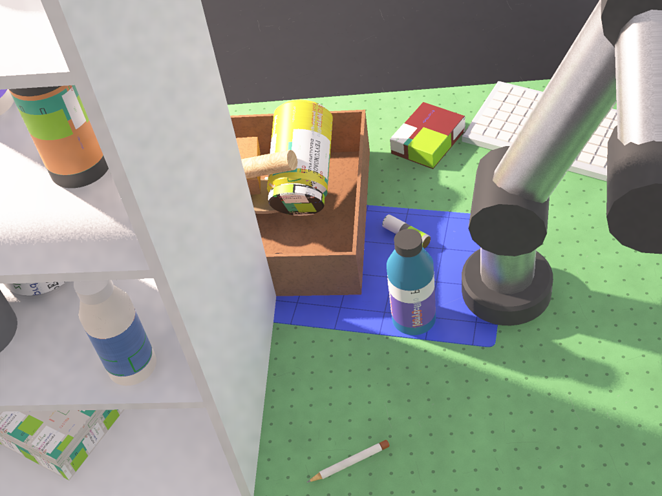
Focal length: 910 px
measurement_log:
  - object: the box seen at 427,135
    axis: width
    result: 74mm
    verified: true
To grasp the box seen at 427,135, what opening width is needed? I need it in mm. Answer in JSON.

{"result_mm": 74}

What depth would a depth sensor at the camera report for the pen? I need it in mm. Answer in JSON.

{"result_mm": 963}

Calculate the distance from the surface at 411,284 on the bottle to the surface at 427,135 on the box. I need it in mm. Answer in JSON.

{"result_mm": 327}

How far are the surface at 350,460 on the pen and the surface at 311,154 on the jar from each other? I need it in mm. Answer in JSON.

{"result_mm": 382}

